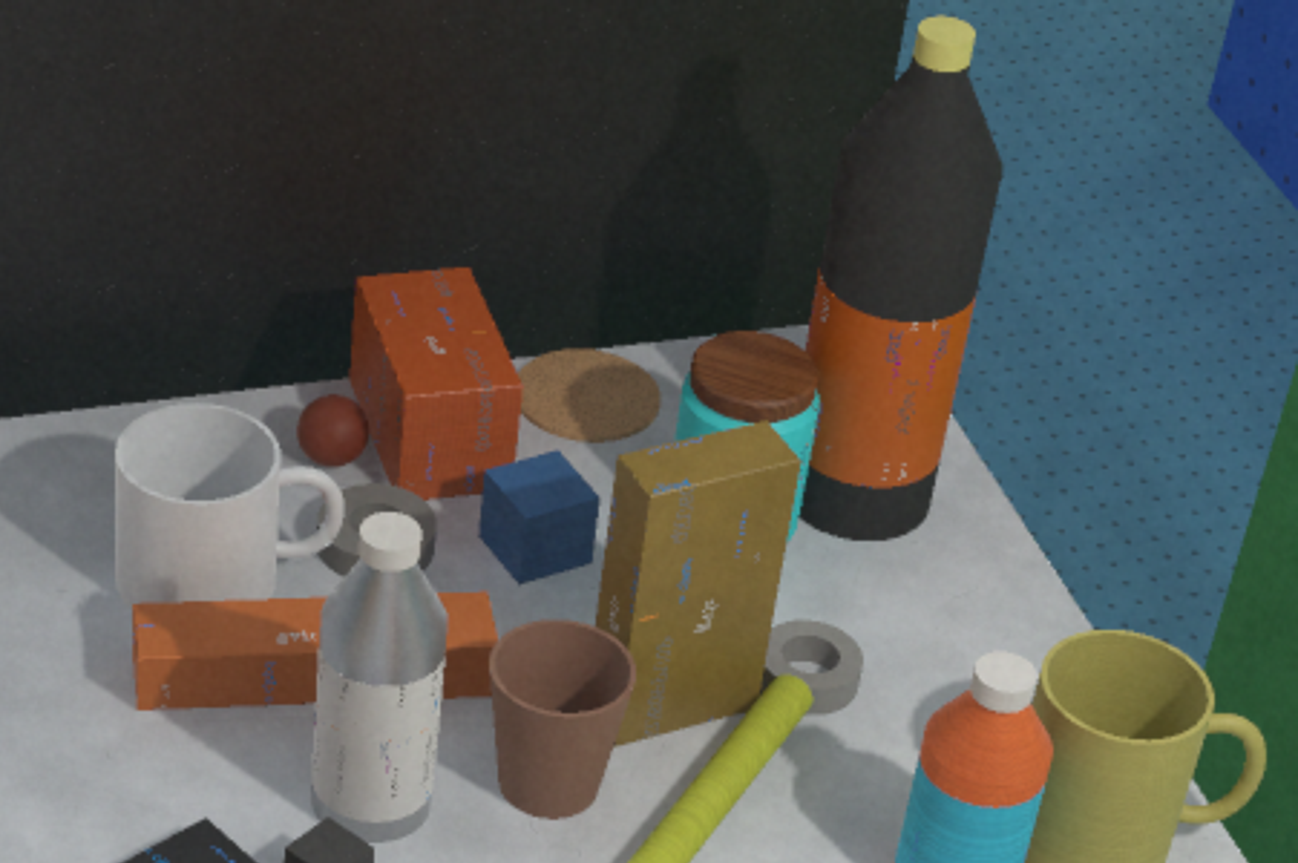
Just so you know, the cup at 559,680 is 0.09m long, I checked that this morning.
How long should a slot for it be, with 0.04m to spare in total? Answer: 0.13m
